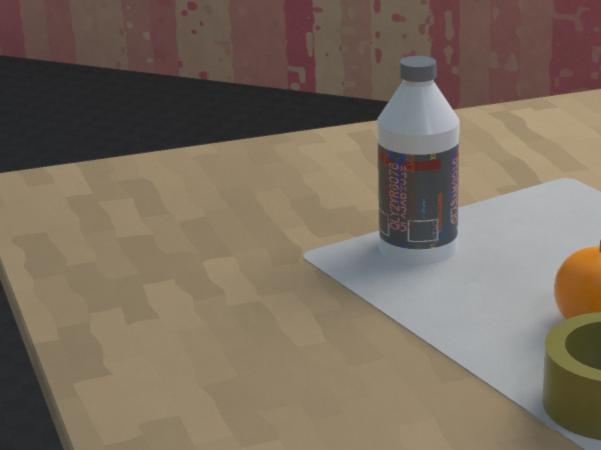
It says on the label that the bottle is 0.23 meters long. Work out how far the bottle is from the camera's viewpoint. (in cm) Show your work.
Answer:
Physical span ~ 23.0 cm (from the question)
Edges: (418, 56), (418, 264)
Span in the image = 264 - 56 = 208 px
Focal length ~ 1440 px
Distance from the camera = focal length * physical span / span in the image = 1440 * 23.0 / 208 = 159.2 cm
